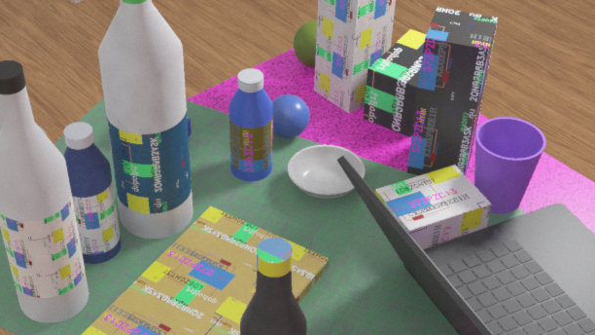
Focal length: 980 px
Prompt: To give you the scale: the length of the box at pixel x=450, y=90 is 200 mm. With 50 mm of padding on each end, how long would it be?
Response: 300 mm

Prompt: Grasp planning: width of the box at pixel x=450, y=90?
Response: 75 mm

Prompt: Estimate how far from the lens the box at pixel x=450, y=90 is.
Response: 1160 mm

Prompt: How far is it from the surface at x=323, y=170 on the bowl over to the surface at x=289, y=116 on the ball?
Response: 85 mm

